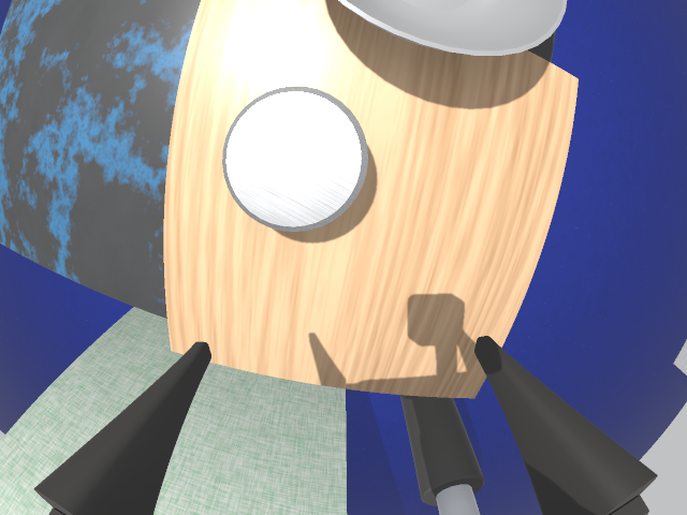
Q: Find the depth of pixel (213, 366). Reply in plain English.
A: The depth is 643 mm.
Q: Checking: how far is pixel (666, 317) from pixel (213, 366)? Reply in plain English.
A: About 2416 mm, straight-line.
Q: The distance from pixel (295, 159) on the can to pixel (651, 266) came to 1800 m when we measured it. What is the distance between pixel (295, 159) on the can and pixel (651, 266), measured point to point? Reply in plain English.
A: 1800 m can't be right. It looks like about 1839 mm.
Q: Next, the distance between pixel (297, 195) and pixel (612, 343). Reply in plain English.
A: Approximately 1856 mm.
